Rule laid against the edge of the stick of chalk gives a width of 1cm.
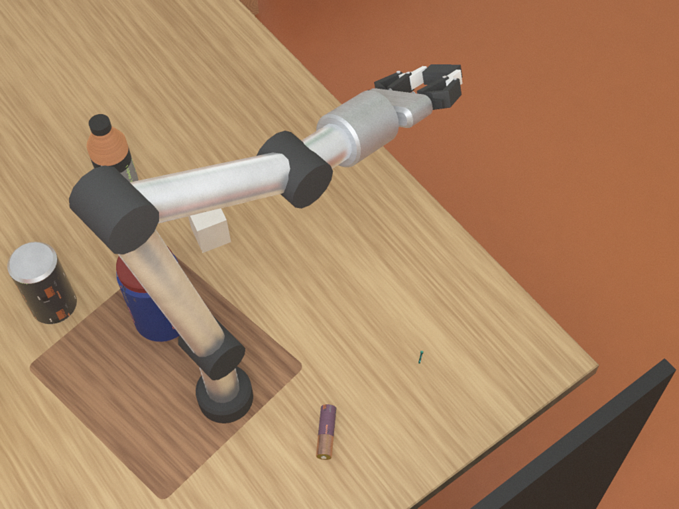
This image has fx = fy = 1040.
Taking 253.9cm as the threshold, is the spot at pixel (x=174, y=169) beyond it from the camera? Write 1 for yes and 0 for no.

0

